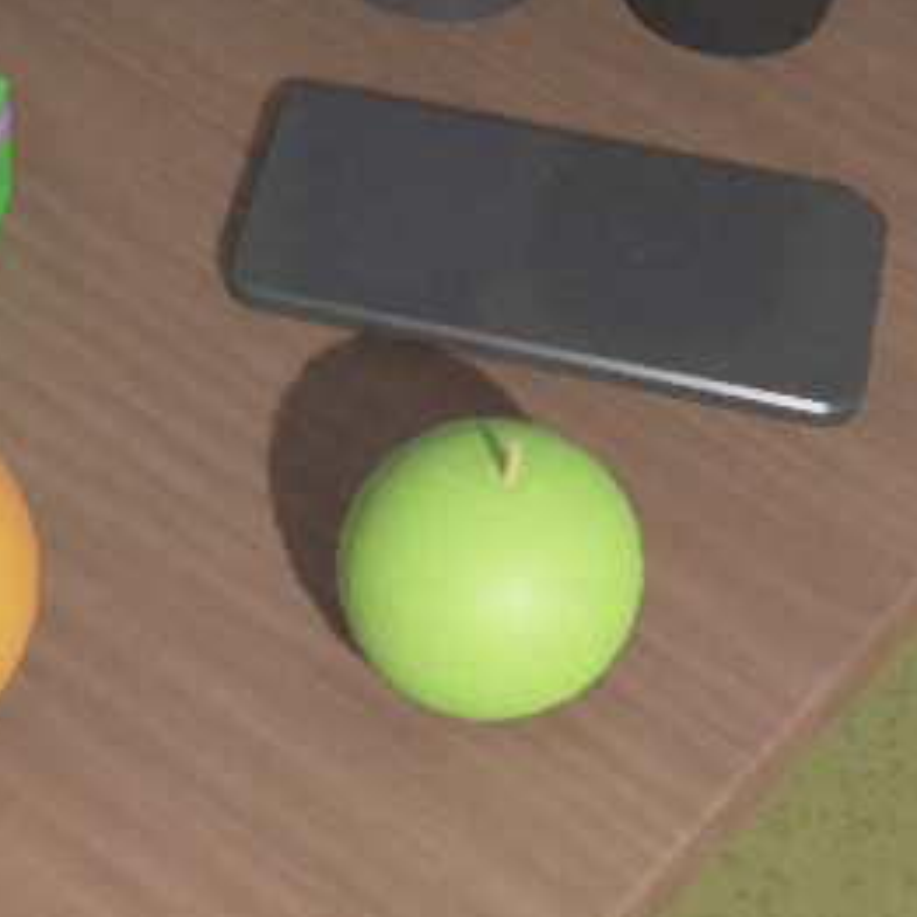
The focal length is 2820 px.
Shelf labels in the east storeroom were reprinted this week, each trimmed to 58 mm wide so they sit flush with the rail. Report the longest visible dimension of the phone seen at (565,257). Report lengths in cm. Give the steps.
Depth ≈ 65.8 cm
Edge pixels: (248, 192), (873, 317)
Span in the image = √((873 − 248)² + (317 − 192)²) = 637 px
Real span = depth × span in the image ÷ focal length = 65.8 × 637 ÷ 2820 = 14.9 cm
